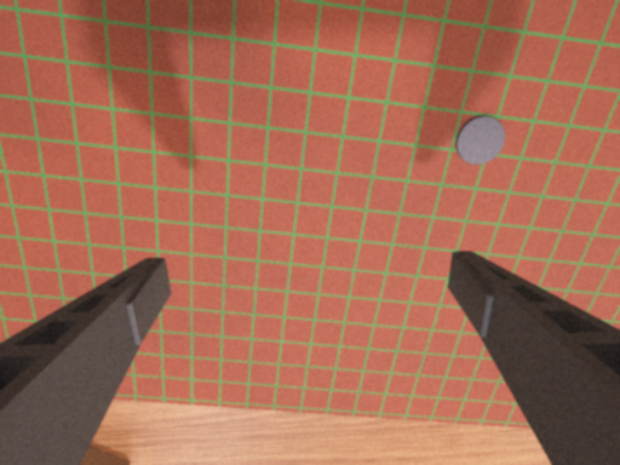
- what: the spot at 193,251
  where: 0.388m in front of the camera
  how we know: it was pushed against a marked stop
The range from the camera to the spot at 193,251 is 0.388m.
